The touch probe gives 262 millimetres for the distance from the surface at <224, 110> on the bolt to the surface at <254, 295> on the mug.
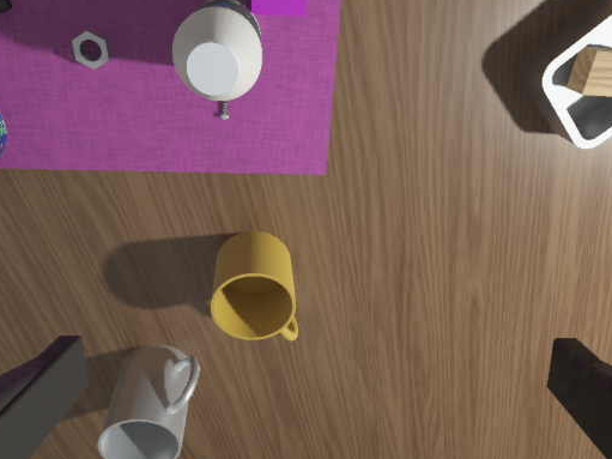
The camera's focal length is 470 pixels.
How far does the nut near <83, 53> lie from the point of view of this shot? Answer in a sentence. The depth is 489 millimetres.
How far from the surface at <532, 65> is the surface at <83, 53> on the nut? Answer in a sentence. I get 487 millimetres.
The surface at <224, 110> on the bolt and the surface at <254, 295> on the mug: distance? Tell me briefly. Straight line: 262 millimetres.
